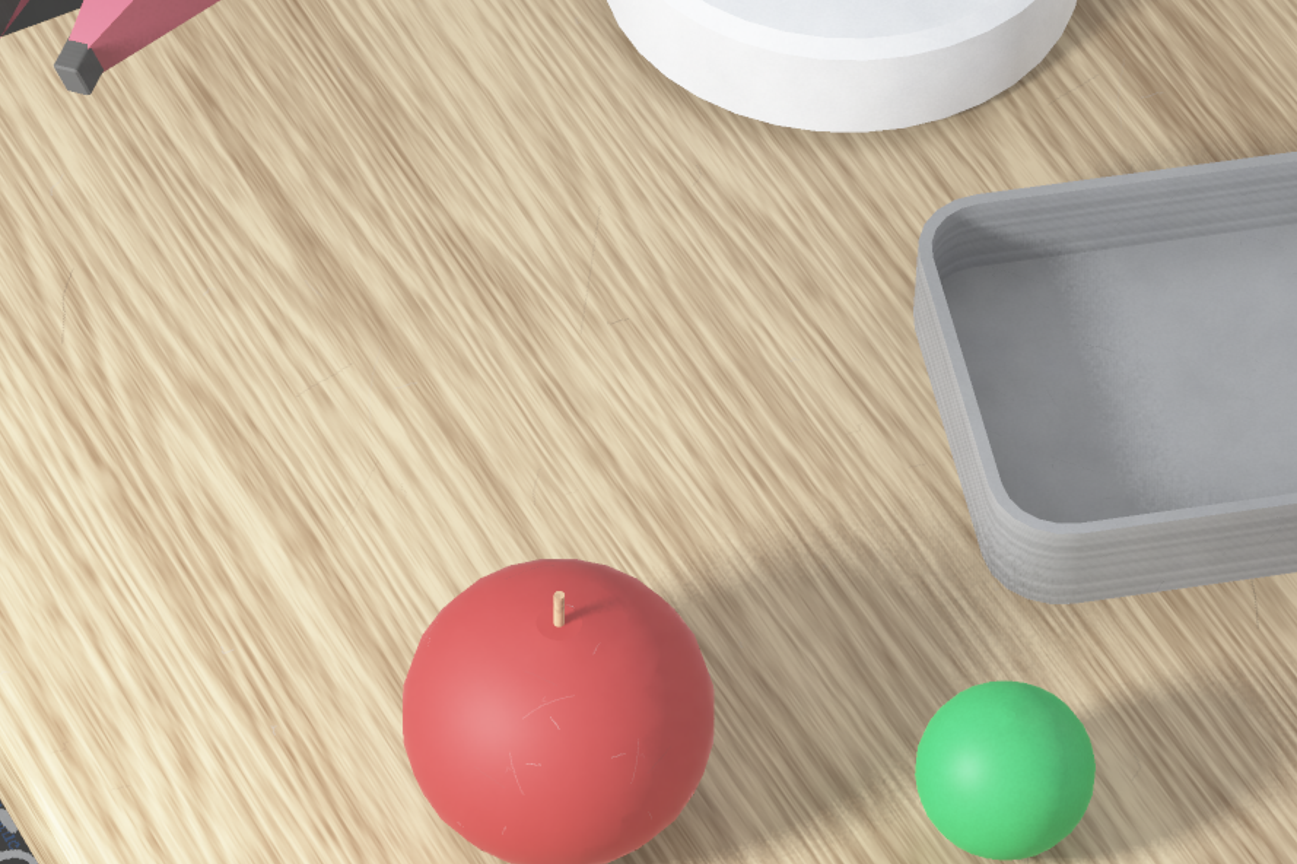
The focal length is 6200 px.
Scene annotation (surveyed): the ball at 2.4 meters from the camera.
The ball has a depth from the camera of 2.4 meters.
